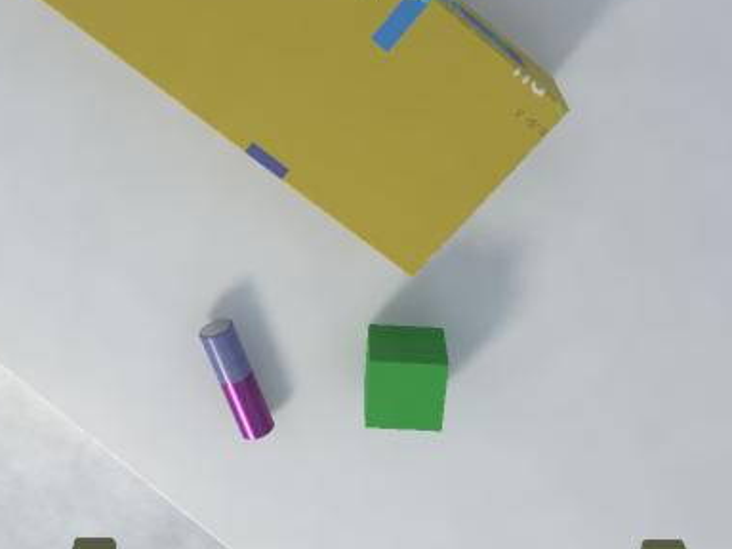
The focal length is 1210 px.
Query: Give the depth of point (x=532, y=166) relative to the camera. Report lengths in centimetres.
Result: 45.4
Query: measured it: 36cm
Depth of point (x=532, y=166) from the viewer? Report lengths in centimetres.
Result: 36
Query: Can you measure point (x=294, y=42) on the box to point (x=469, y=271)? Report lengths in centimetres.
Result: 9.9
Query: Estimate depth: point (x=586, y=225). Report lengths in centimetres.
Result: 36.8
